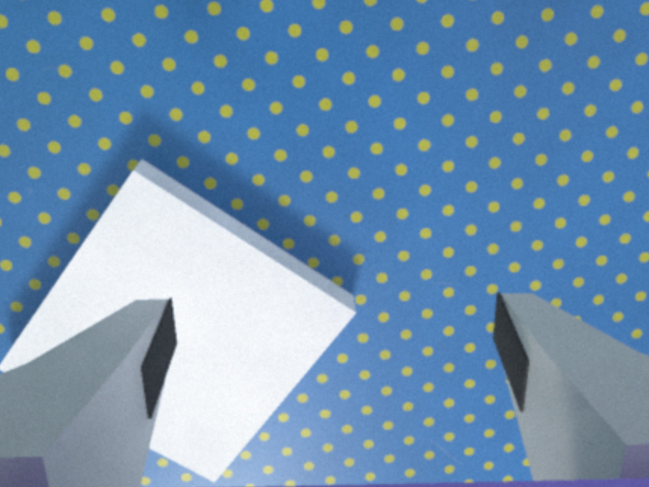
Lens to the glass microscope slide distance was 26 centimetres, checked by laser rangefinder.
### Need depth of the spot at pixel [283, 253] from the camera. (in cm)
17.8cm

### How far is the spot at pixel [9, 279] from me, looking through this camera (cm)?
18cm

